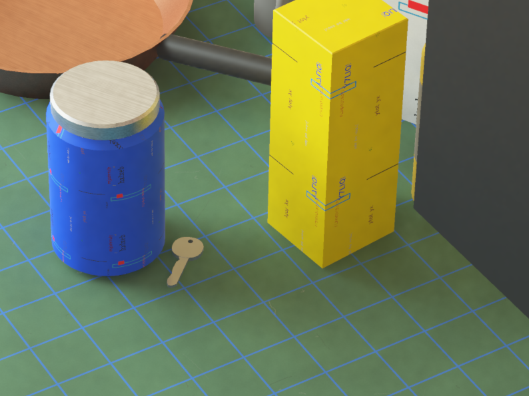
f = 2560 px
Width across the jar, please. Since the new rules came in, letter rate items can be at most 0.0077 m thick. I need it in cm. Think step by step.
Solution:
Depth ~ 189.2 cm
Edges: (48, 169), (164, 167)
Size in pixels = sqrt((164 - 48)**2 + (169 - 167)**2) = 116 px
Physical size = depth * size in pixels / focal length = 189.2 * 116 / 2560 = 8.6 cm
